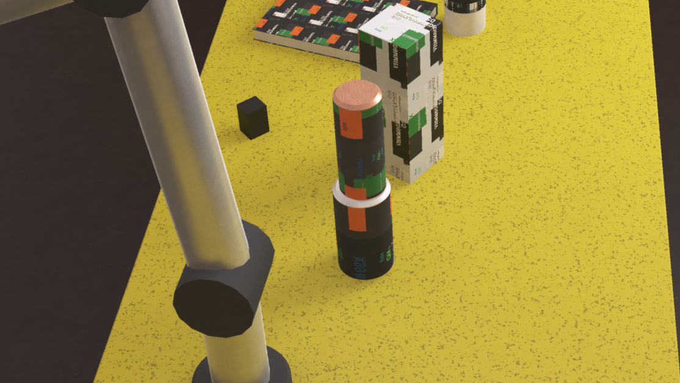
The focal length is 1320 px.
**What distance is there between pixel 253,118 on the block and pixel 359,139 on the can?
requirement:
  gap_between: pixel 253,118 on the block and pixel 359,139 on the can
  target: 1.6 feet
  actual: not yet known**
approx. 1.2 feet

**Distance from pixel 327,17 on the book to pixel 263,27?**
approx. 0.3 feet

